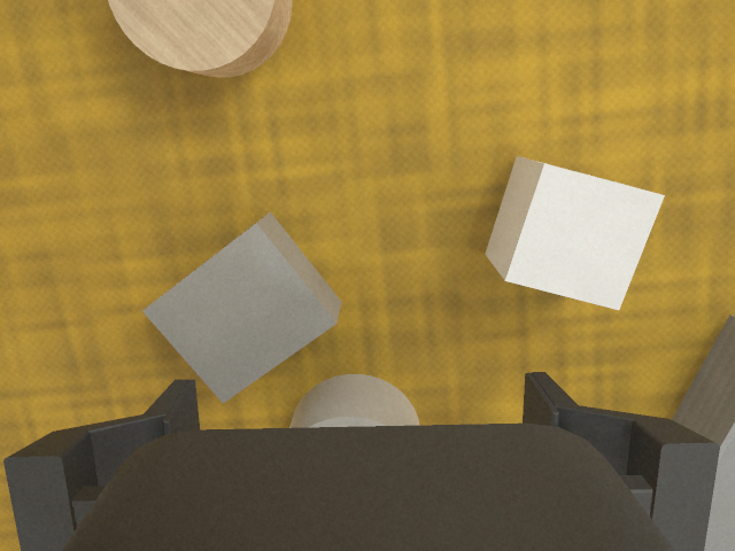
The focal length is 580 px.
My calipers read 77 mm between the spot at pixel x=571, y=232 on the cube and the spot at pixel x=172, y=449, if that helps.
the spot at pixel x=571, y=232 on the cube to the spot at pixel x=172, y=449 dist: 77 mm
